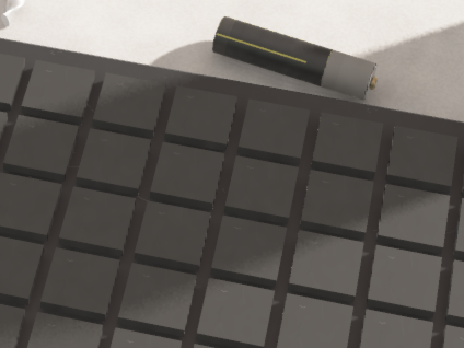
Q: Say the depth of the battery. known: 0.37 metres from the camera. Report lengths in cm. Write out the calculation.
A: Depth = 37.0 cm (as stated)
There's nothing to calculate: the depth is 37.0 cm.
